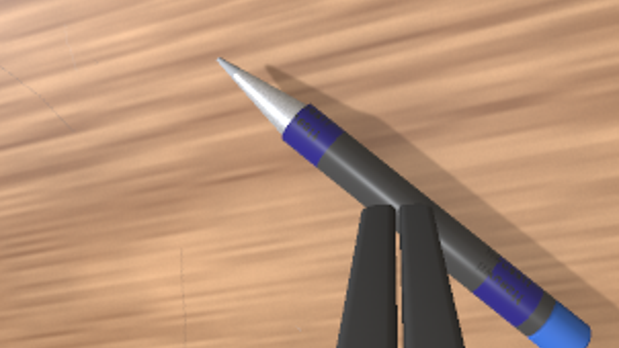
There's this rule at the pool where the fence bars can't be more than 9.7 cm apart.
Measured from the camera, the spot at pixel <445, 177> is 17 cm away.
